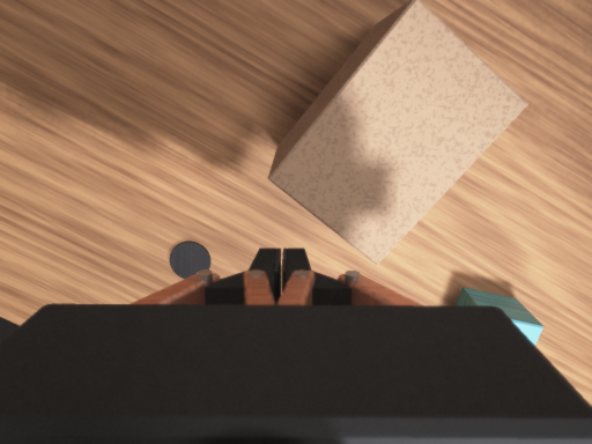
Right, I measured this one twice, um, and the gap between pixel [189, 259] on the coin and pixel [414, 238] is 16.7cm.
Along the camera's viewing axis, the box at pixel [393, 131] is 20.6cm out.
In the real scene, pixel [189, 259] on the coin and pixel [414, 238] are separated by 16.7cm, point to point.
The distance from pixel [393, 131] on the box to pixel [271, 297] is 9.7cm.
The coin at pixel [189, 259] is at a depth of 33.8cm.
